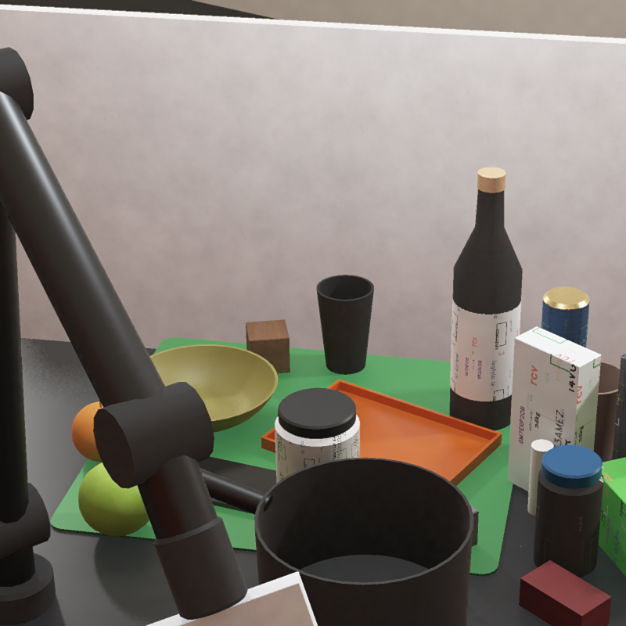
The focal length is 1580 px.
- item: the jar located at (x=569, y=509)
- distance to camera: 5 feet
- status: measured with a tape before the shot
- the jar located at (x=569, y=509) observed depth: 5 feet
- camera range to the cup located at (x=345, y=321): 6 feet
